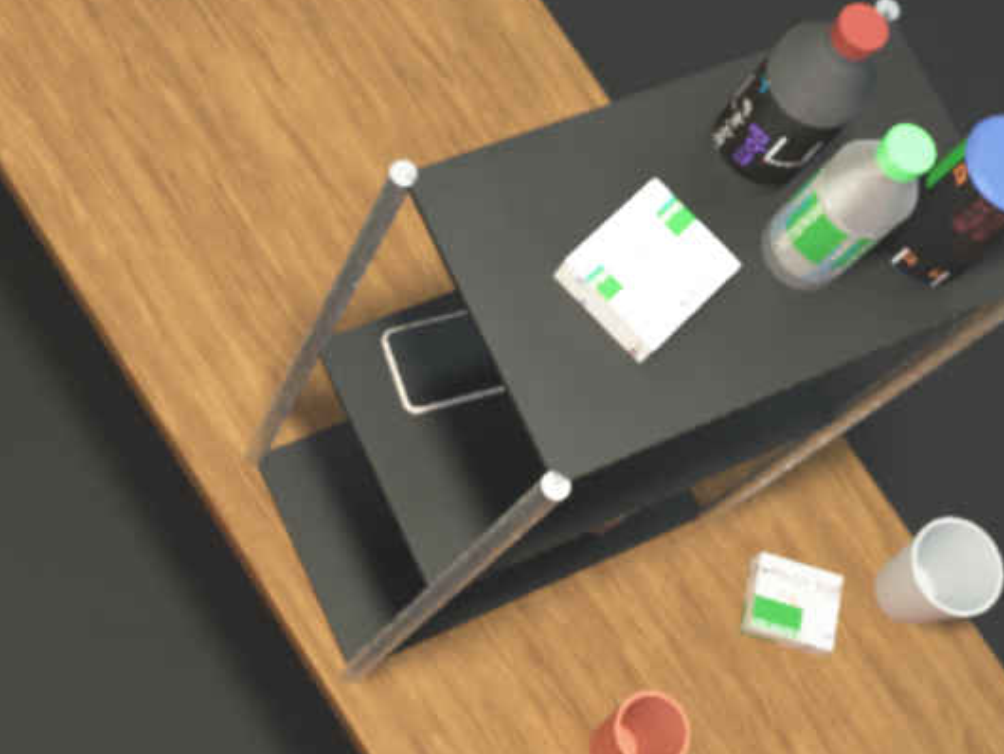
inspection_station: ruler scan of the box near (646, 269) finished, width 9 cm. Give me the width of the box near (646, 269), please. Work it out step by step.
Real size ≈ 9.0 cm (from the question)
Answer: 9.0 cm
